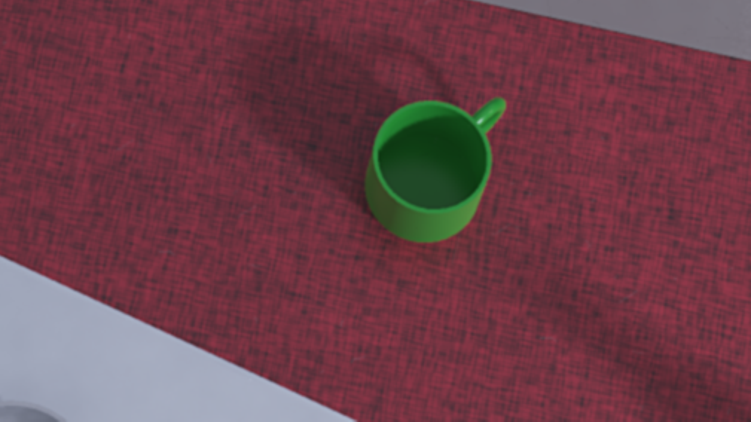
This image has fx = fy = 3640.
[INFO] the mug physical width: 0.09 m.
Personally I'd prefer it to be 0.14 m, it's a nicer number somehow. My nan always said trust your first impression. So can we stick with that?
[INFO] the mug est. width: 0.09 m.
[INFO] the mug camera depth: 2.77 m.
